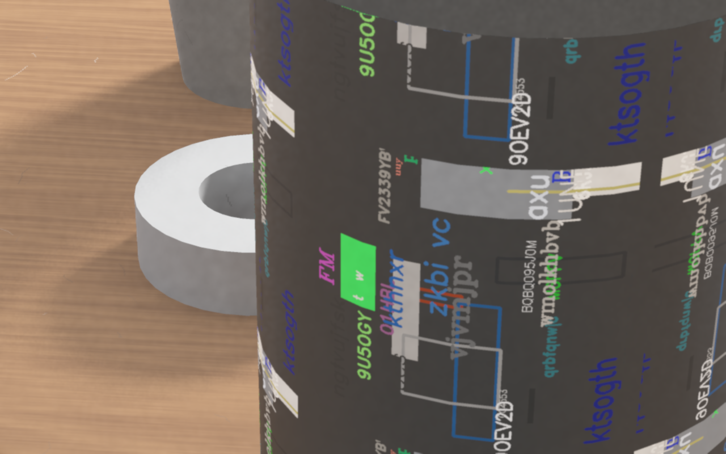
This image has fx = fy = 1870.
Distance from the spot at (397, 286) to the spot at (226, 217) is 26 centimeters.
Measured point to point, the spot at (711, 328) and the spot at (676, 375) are 1.2 centimeters apart.
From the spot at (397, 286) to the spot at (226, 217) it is 26 centimeters.
